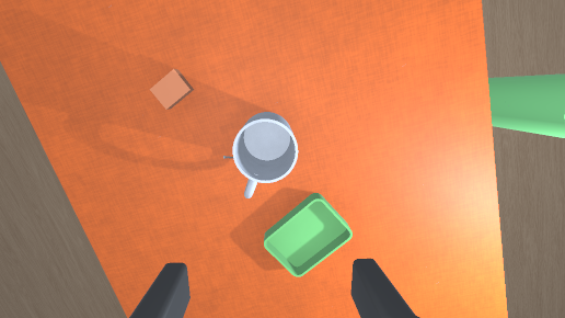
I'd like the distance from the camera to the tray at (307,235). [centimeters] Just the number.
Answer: 44.1
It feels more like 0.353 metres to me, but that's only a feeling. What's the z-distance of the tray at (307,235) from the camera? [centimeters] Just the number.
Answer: 44.1
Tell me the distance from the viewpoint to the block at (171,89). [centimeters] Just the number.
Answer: 36.8
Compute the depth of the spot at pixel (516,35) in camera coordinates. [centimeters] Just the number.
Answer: 111.2
